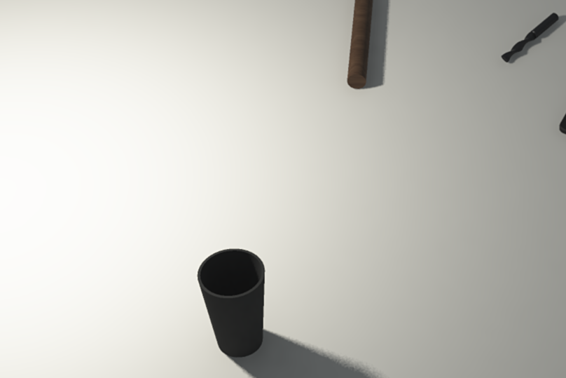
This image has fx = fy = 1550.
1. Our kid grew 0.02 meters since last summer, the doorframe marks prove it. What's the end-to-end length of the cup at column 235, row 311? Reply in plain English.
It comes to about 0.12 meters.
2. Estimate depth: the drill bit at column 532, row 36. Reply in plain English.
The camera is 2.08 meters from the drill bit at column 532, row 36.
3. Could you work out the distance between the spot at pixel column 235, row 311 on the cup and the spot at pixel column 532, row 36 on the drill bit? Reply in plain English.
Estimated: 0.65 meters.
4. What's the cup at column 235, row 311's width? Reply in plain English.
Just about 0.06 meters.
